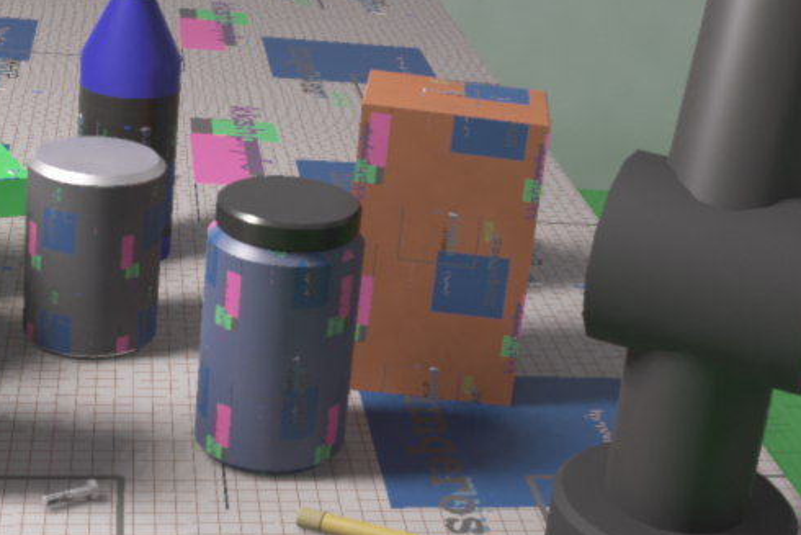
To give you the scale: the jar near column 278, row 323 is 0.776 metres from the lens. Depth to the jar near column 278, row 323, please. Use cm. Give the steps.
Depth ≈ 77.6 cm (your figure)
Answer: 77.6 cm
